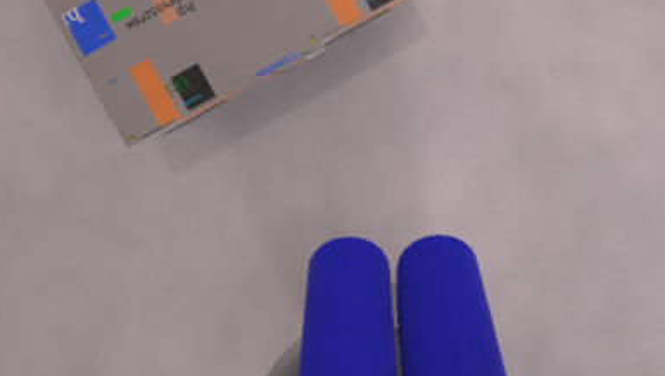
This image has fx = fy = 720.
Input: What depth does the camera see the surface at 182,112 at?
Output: 28.1 centimeters.
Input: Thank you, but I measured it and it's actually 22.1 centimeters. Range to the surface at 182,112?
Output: 22.1 centimeters.
